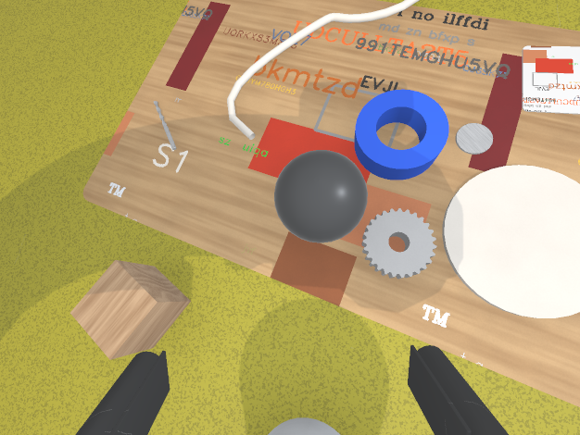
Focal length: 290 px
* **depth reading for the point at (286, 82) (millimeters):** 242
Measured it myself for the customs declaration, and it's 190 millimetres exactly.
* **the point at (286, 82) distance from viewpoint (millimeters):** 190
